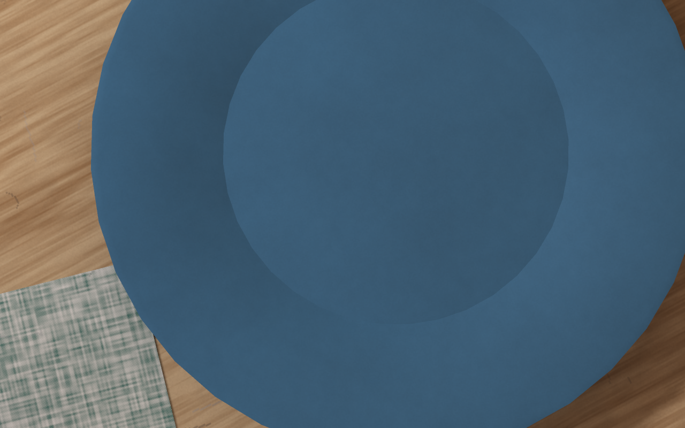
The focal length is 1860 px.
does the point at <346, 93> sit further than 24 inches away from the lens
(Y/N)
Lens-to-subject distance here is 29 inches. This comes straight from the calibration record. Y
